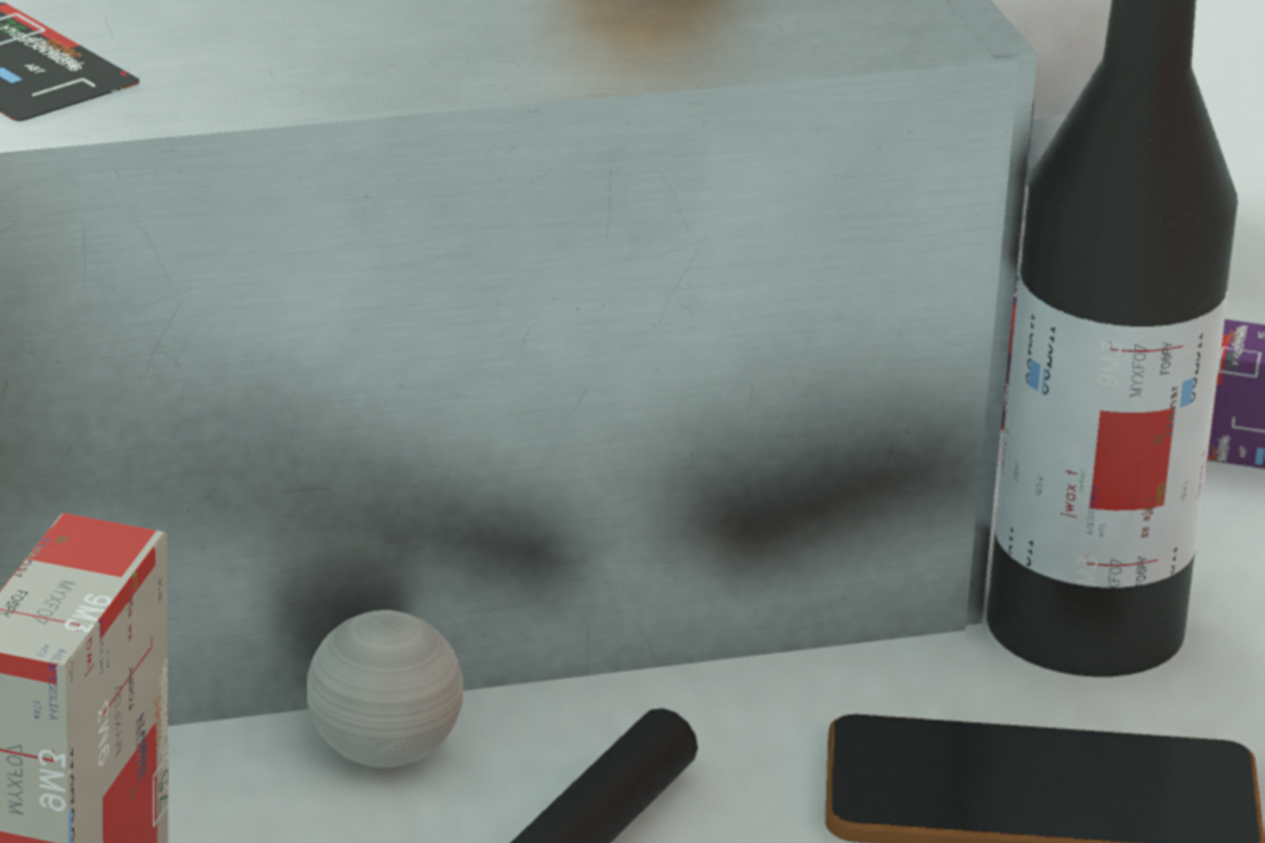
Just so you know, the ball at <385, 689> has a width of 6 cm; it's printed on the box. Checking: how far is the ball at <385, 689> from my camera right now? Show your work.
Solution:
Physical span ≈ 6.0 cm (as stated)
Opposite edges: (307, 688), (462, 688)
Span in the image = 462 - 307 = 155 px
Focal length ≈ 4570 px
Depth = focal length × physical span / span in the image = 4570 × 6.0 / 155 = 176.9 cm
